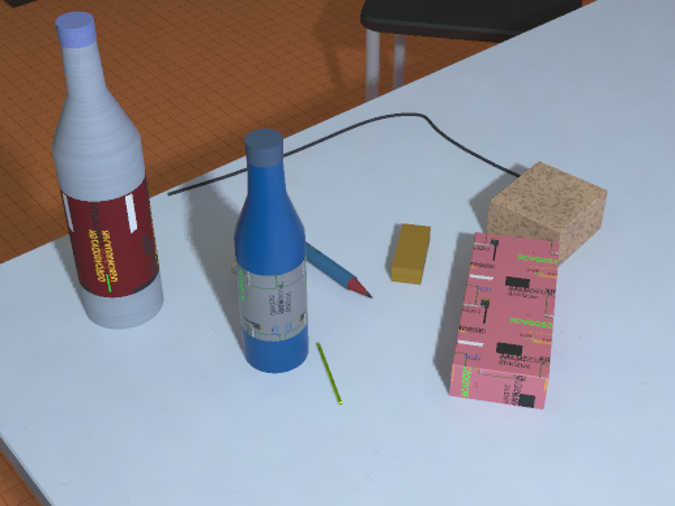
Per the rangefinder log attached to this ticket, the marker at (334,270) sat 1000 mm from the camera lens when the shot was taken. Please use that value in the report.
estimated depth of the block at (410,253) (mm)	1011
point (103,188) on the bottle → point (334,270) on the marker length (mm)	241
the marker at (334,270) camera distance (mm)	1000
